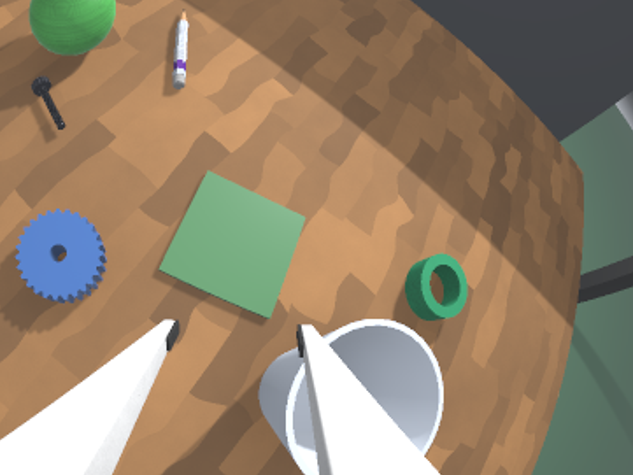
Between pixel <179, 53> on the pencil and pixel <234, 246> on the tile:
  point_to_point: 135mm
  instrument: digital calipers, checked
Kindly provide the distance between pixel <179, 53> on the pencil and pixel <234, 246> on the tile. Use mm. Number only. 135
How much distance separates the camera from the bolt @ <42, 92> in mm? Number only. 164
